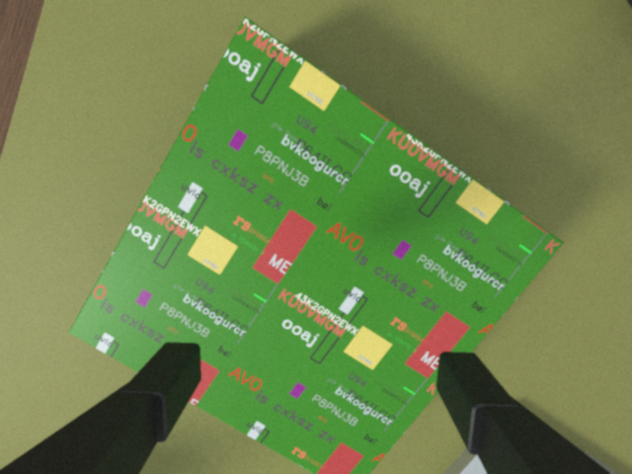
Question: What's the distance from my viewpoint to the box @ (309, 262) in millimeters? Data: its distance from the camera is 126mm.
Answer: 126

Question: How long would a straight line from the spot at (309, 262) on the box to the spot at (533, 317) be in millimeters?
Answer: 120

